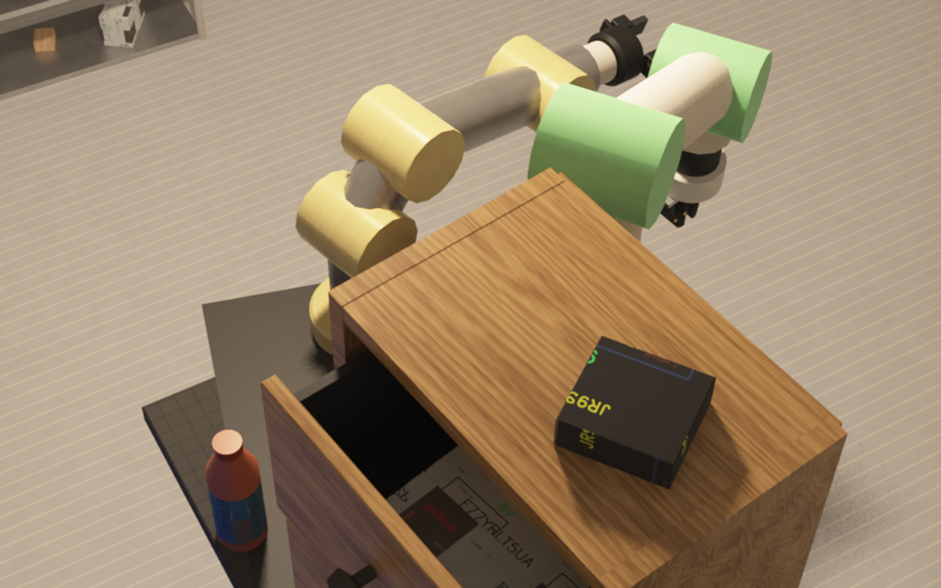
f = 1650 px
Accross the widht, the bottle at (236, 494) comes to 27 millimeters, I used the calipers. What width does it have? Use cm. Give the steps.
True size = 2.7 cm (your figure)
So the width is 2.7 cm.
